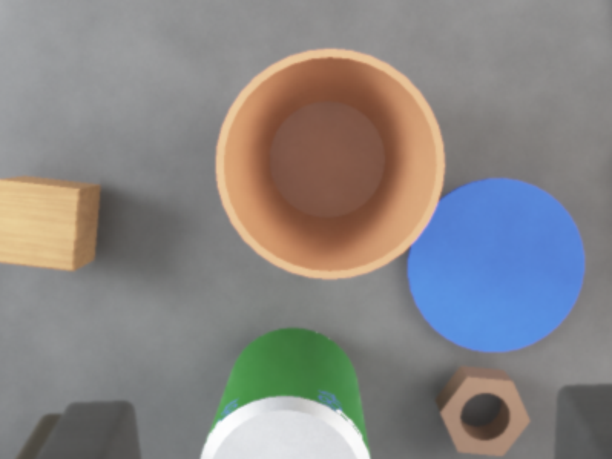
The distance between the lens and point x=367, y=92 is 370 mm.
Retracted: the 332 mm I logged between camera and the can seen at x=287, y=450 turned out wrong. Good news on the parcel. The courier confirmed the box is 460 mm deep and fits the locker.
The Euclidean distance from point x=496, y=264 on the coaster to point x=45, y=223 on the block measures 218 mm.
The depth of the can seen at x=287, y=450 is 309 mm.
